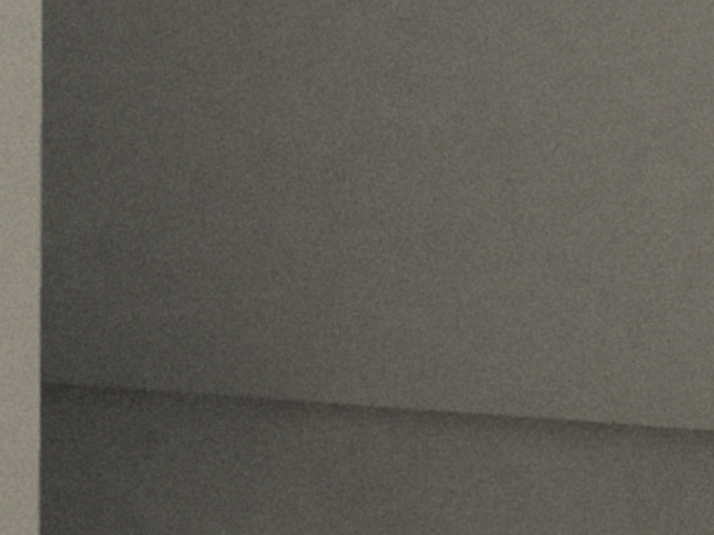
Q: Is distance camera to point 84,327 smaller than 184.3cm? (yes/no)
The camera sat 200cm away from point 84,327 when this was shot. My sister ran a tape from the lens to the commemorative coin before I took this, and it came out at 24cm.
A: no
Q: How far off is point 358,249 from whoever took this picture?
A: 197cm
